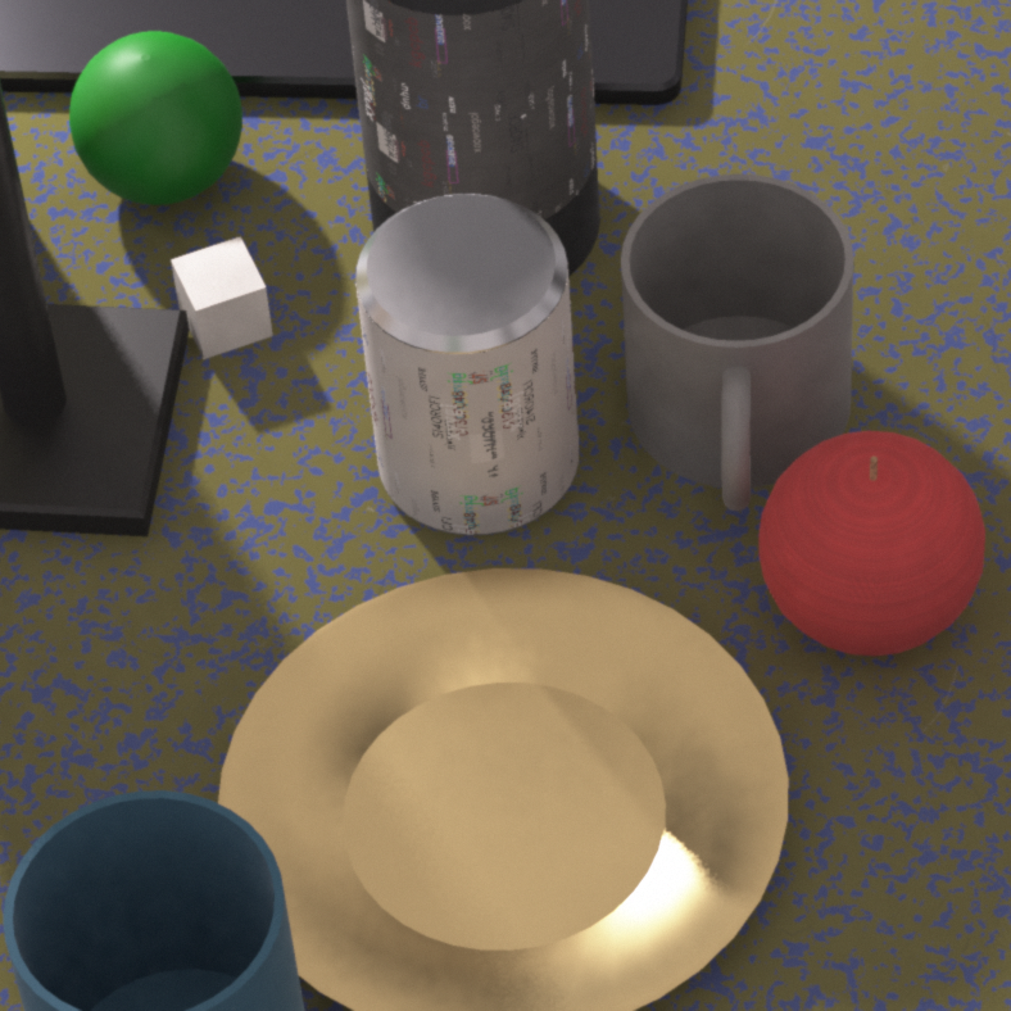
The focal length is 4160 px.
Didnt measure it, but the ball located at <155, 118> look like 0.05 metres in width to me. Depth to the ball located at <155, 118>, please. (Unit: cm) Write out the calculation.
Physical size ≈ 6.5 cm
Endpoints: (82, 162), (228, 74)
Size in pixels = √((228 - 82)² + (162 - 74)²) = 170 px
Distance from the camera = focal length × physical size / size in pixels = 4160 × 6.5 / 170 = 159.1 cm
